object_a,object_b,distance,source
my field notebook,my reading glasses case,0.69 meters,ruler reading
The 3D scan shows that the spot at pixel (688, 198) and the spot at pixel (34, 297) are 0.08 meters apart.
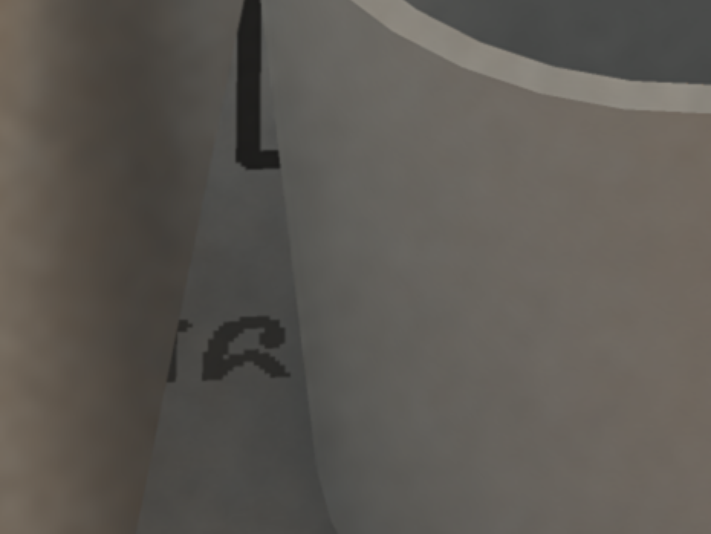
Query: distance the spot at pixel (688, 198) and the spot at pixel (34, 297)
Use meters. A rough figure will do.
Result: That's given as 0.08 meters.
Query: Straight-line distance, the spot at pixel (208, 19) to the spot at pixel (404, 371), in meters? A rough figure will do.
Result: It comes to 0.1 meters.
